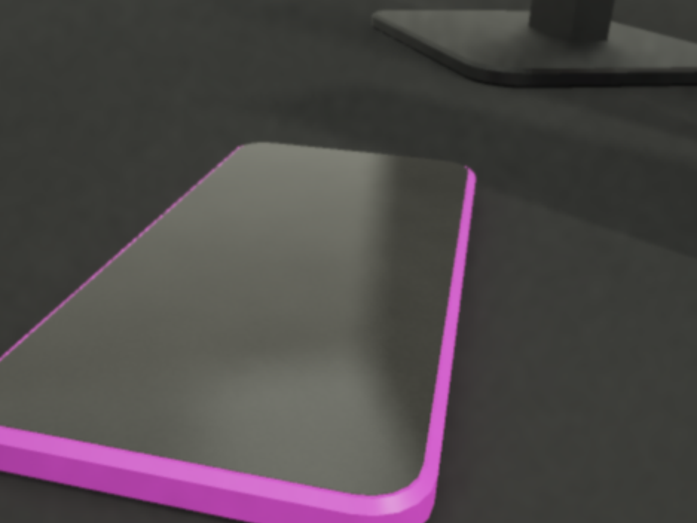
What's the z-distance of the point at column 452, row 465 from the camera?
5 inches
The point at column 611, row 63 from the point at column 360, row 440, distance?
14 inches
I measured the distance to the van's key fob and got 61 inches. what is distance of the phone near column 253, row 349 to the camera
5 inches
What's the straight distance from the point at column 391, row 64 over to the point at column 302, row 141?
6 inches
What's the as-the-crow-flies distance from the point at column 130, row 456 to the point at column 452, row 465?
2 inches
